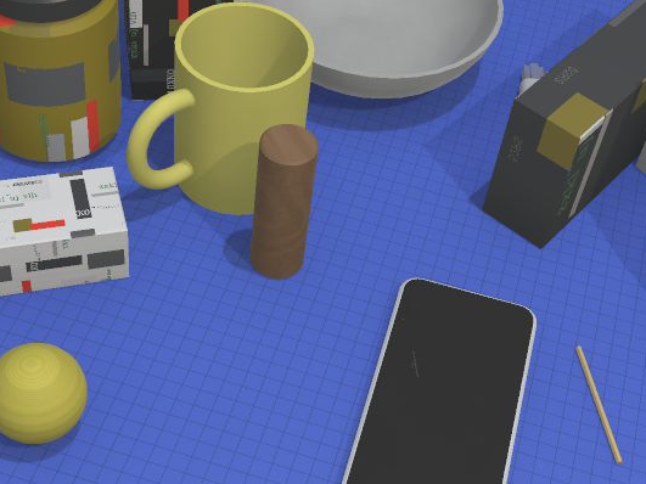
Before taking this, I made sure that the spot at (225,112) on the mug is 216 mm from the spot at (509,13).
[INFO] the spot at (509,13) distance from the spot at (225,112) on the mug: 216 mm
